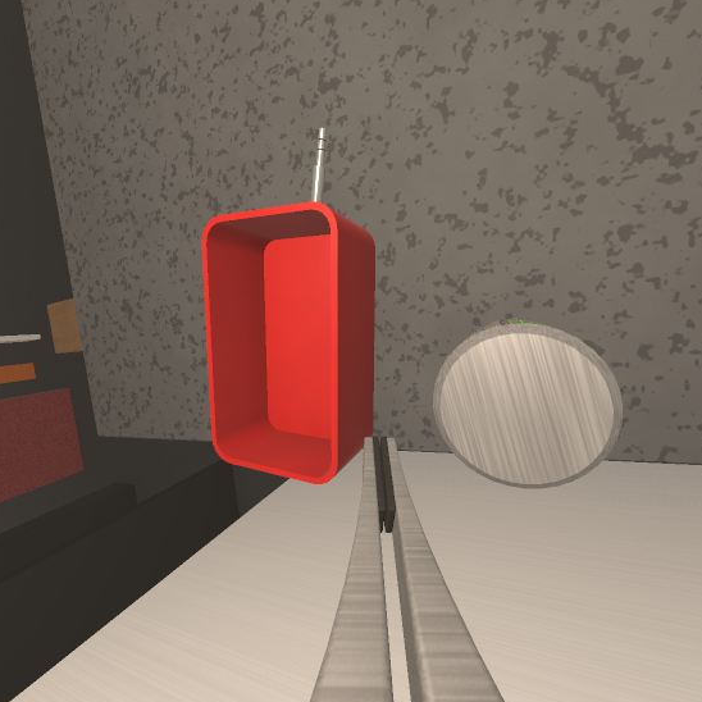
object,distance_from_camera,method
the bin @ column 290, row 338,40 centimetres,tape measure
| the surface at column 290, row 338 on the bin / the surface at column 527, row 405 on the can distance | 28.2 centimetres |
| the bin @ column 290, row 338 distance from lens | 40 centimetres |
